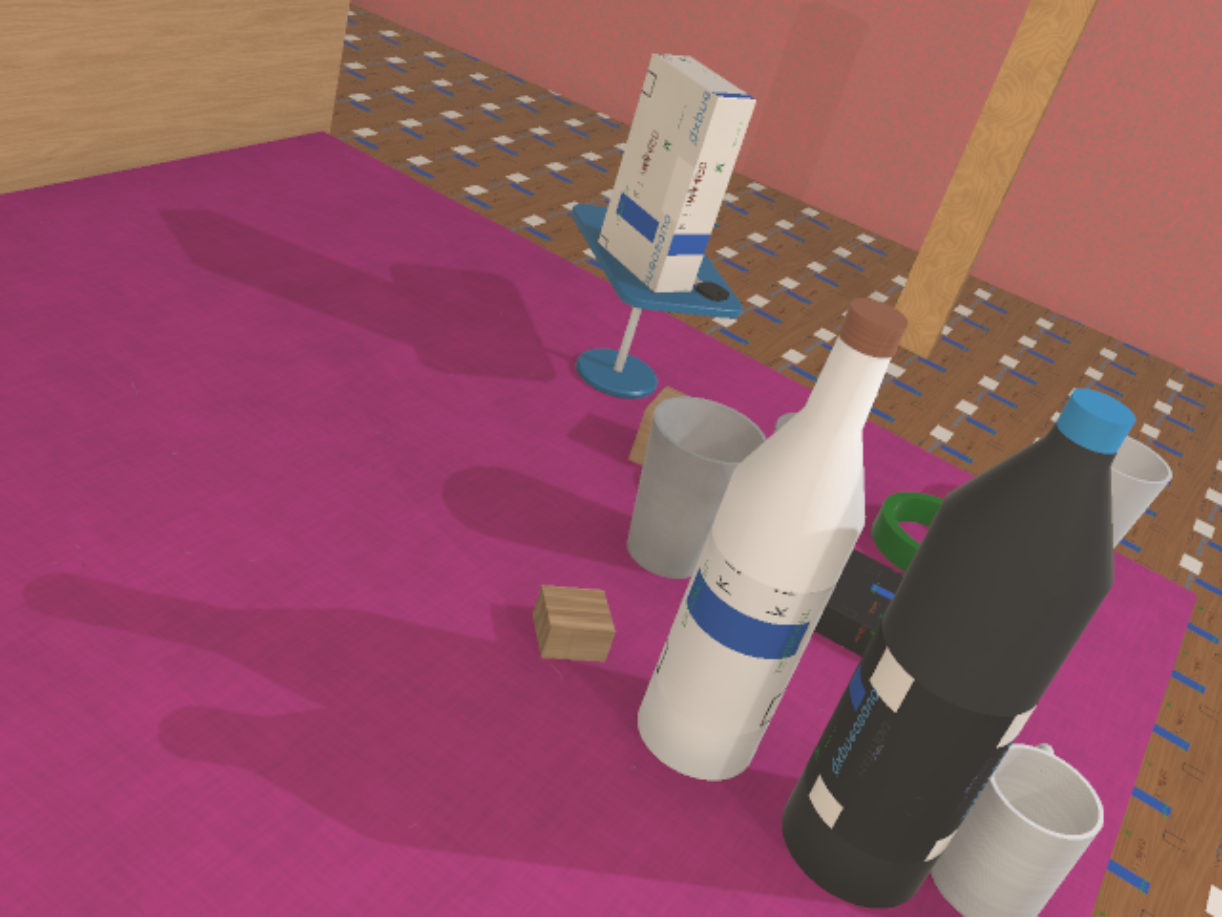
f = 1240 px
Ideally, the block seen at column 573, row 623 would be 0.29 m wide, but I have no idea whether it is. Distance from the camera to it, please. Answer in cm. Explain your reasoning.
True size ≈ 5.1 cm
Edge pixels: (532, 620), (611, 625)
Apparent size = √((611 − 532)² + (625 − 620)²) = 79 px
Depth = focal length × true size / apparent size = 1240 × 5.1 / 79 = 80.1 cm
